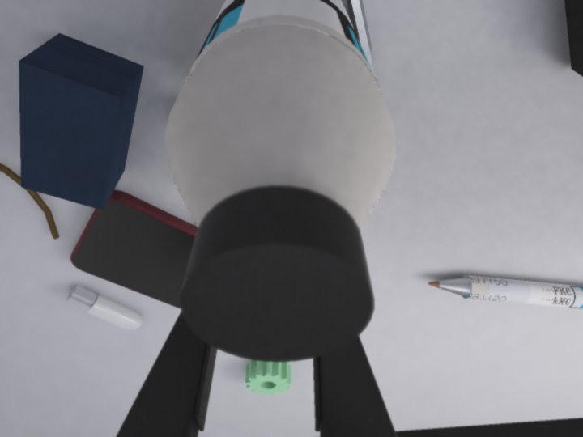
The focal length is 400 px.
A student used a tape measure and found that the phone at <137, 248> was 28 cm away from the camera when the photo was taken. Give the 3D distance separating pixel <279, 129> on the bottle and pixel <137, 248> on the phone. 22.9 cm
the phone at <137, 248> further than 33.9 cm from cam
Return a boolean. False
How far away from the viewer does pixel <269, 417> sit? 48.8 cm
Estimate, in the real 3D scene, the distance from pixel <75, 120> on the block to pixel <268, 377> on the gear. 29.3 cm
